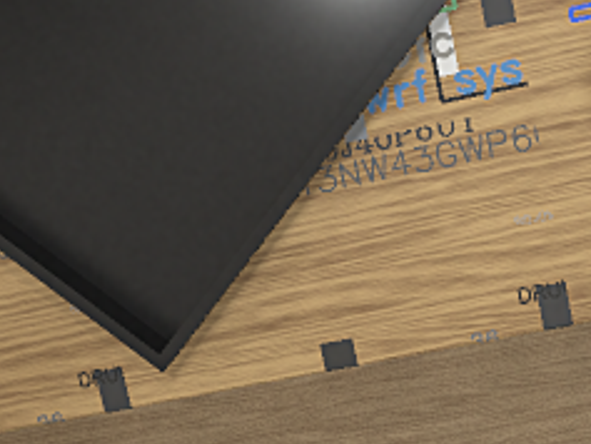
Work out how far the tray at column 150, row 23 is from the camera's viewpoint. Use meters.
Looks like 0.333 m.
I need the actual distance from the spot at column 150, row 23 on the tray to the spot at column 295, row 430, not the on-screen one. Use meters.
Straight line: 0.929 m.
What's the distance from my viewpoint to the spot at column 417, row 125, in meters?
The spot at column 417, row 125 sits about 0.326 m away.
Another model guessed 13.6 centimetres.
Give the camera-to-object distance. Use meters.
That's 0.326 m.
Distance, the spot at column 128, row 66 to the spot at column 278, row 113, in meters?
My estimate is 0.073 m.
